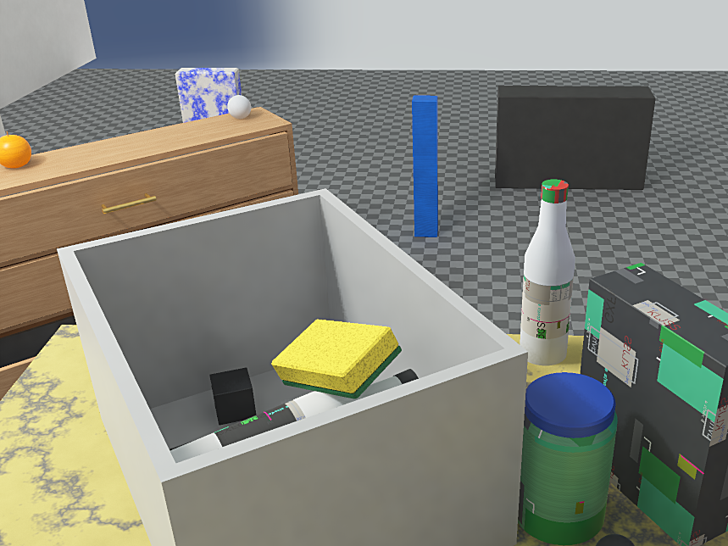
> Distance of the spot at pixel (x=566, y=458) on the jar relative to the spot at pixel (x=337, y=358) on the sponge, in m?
Straight line: 0.219 meters.
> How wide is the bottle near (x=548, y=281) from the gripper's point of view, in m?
Around 0.058 meters, I'd say.
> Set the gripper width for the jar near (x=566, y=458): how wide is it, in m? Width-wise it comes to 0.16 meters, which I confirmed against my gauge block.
From what you told me, 0.16 meters.
